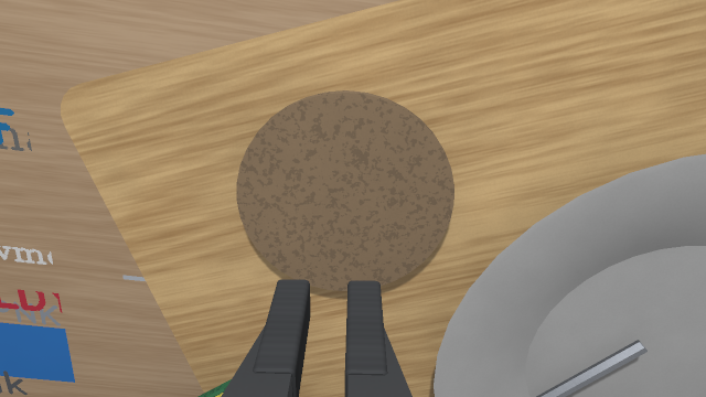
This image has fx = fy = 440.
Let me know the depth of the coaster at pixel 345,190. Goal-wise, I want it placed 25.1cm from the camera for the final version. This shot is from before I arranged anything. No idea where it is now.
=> around 18.2cm
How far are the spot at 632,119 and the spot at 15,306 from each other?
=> around 28.5cm
